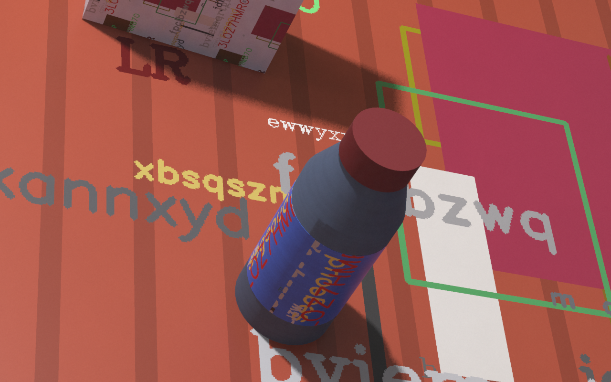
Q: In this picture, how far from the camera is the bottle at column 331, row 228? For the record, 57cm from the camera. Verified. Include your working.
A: Depth ~ 57.0 cm (given)
Answer: 57.0 cm
